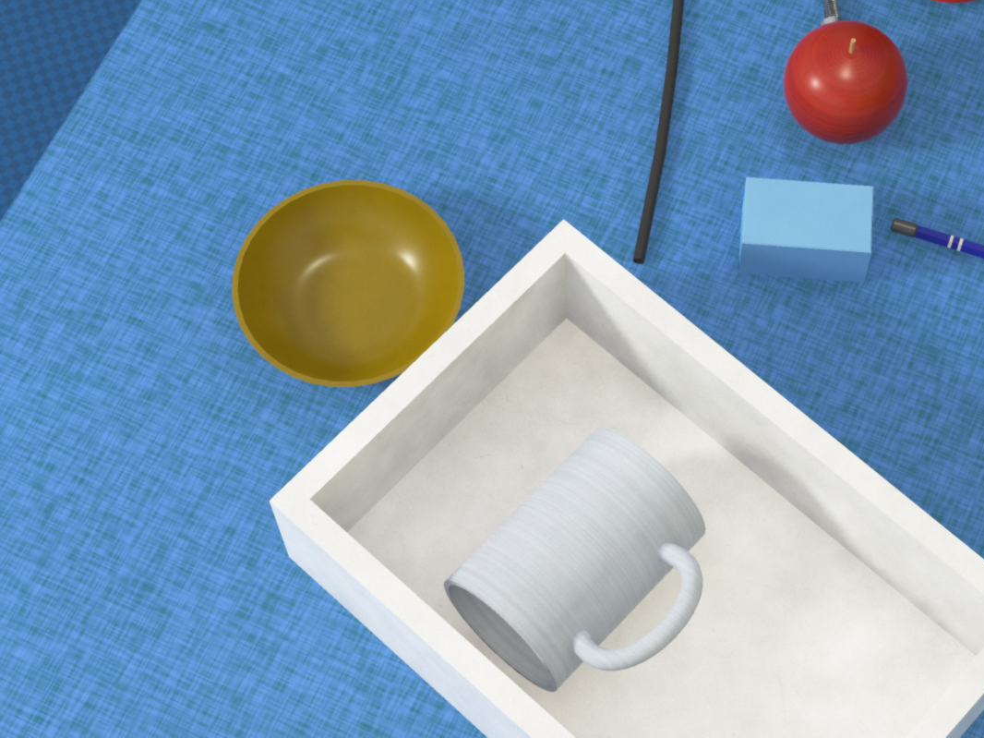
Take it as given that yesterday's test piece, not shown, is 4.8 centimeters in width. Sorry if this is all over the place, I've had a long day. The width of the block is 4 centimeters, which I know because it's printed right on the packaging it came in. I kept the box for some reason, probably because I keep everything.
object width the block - 4 centimeters
